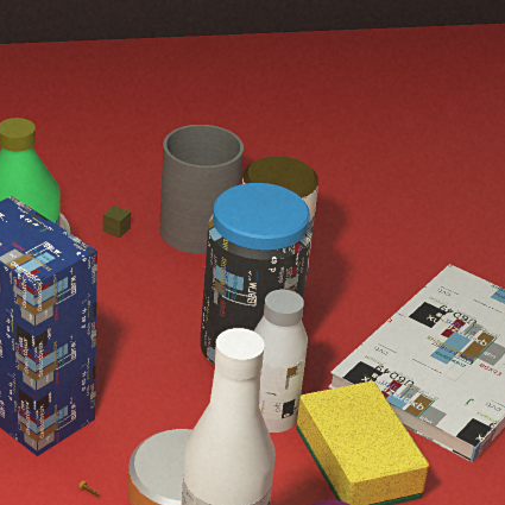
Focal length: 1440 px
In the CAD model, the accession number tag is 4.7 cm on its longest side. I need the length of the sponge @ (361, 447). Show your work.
Depth ≈ 113.0 cm
Endpoints: (330, 390), (395, 504)
Apparent span = √((395 − 330)² + (504 − 390)²) = 131 px
True span = depth × apparent span / focal length = 113.0 × 131 / 1440 = 10.3 cm
